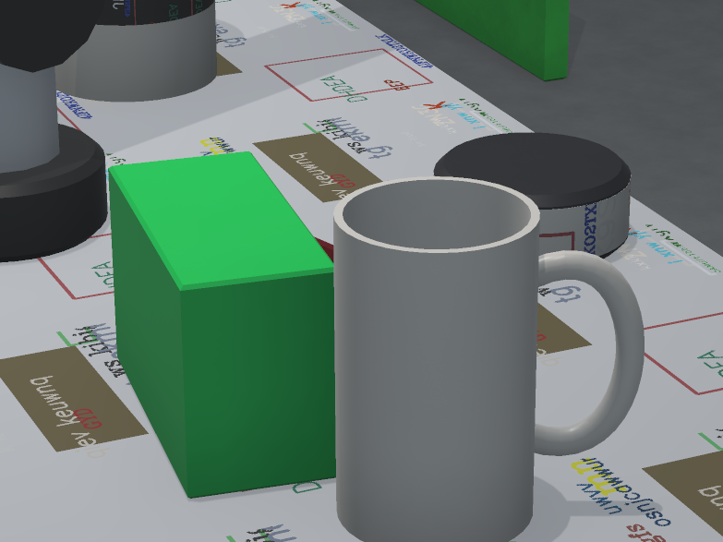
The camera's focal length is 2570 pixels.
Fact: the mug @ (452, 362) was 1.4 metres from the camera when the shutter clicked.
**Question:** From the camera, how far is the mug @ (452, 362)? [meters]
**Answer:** 1.4 metres

